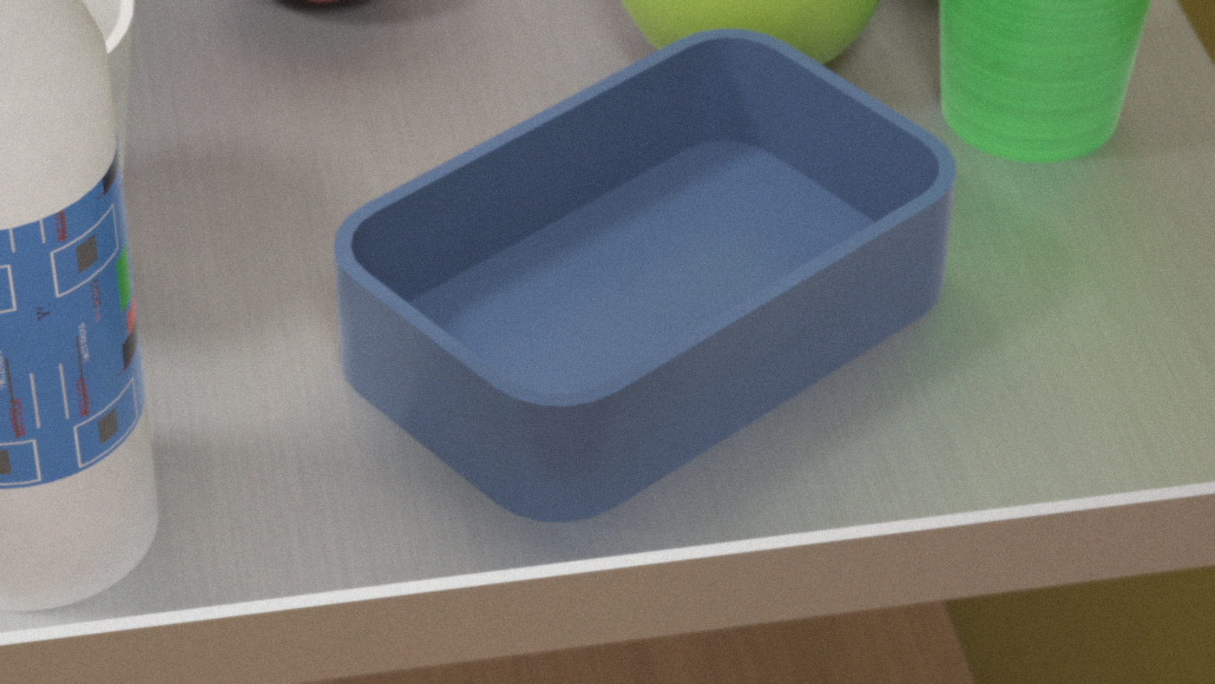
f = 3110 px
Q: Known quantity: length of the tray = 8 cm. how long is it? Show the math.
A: True span = 8.0 cm (your figure)
Answer: 8.0 cm
